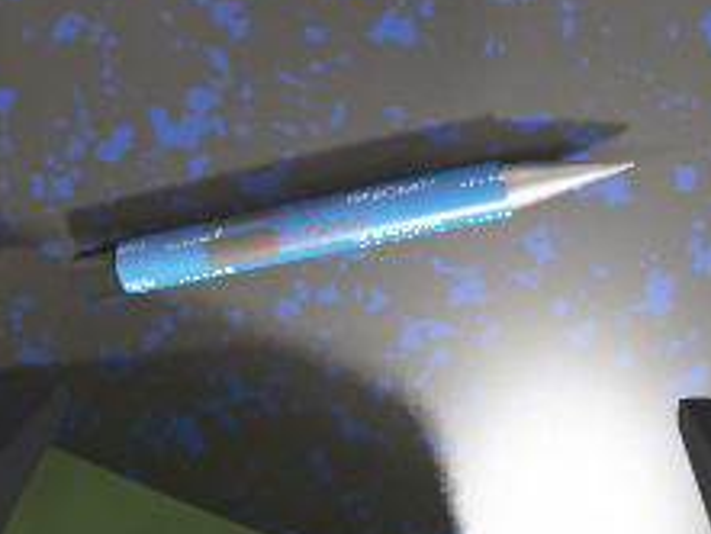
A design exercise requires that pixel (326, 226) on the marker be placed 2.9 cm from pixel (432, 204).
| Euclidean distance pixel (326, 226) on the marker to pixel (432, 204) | 2.4 cm |
